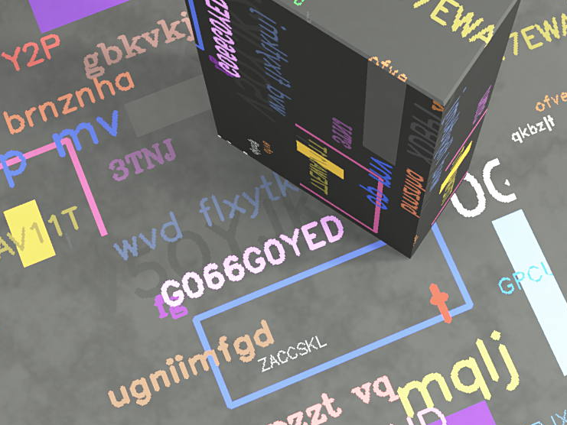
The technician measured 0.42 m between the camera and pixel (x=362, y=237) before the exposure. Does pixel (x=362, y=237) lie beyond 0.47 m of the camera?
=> No
